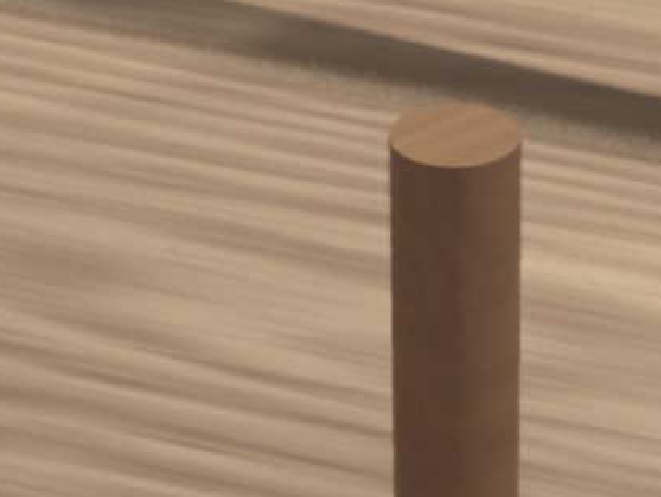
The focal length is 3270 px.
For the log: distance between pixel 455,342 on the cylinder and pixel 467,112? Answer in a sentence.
A string stretched from pixel 455,342 on the cylinder to pixel 467,112 would measure 33mm.
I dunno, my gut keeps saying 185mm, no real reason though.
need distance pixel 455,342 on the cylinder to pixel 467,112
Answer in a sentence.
In the real scene, pixel 455,342 on the cylinder and pixel 467,112 are separated by 33mm, point to point.
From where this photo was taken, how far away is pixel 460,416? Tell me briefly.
Pixel 460,416 has a depth from the camera of 482mm.
